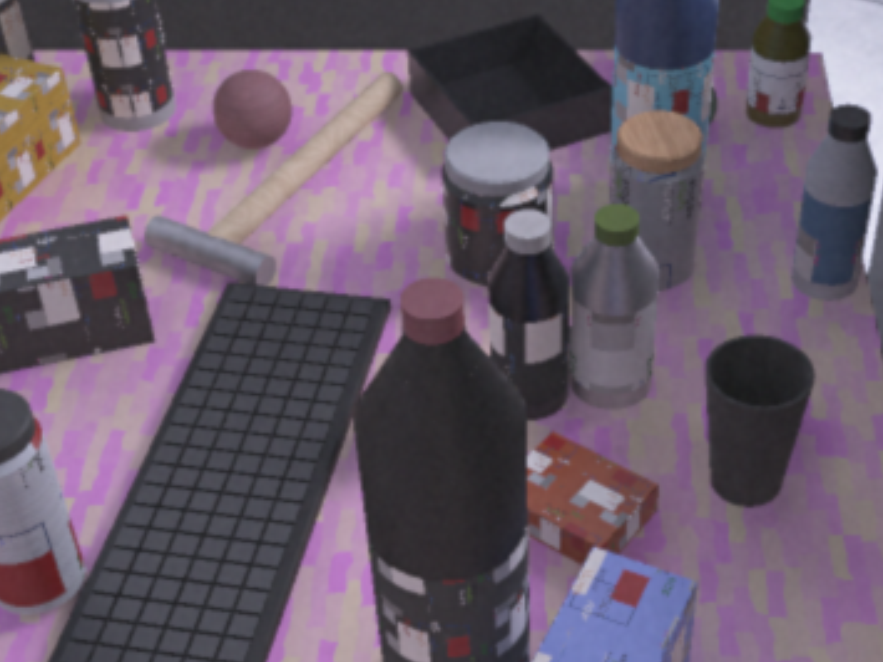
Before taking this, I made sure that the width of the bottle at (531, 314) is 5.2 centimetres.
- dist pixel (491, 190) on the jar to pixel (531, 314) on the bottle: 14.7 centimetres.
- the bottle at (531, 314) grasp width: 5.2 centimetres.
